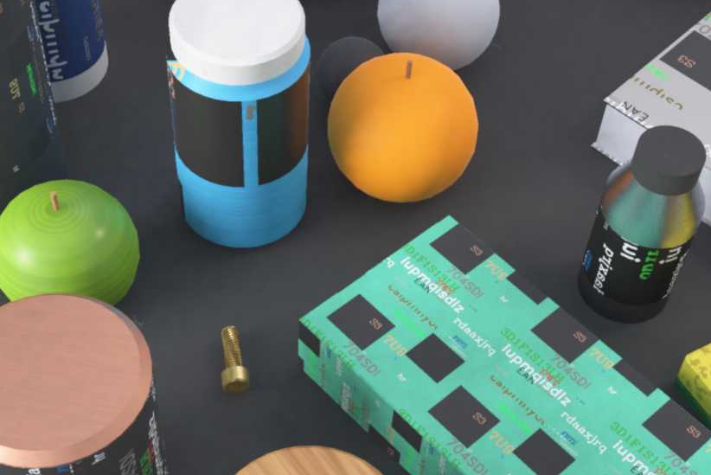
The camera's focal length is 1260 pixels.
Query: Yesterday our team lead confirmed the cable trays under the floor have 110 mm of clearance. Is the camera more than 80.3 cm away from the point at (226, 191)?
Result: no
